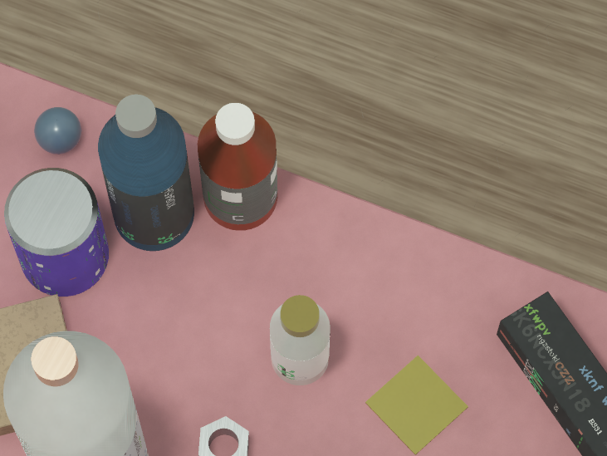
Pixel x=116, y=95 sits 2.74 m from the camera.
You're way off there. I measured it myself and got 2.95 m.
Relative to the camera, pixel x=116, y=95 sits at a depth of 2.95 m.
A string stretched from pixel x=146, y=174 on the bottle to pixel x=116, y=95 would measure 1.22 m.
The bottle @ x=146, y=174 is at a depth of 1.75 m.
